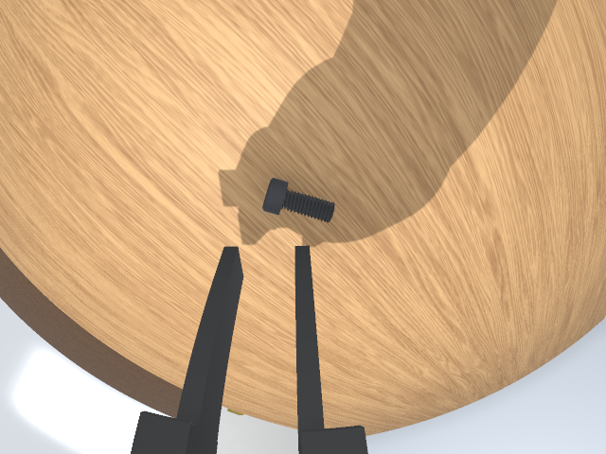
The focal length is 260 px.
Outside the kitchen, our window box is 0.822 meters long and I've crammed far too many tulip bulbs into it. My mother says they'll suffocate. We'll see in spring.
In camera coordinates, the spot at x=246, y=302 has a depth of 0.201 meters.
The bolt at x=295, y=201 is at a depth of 0.134 meters.
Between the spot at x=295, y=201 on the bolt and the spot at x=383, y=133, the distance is 0.058 meters.
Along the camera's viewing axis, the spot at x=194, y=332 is 0.236 meters out.
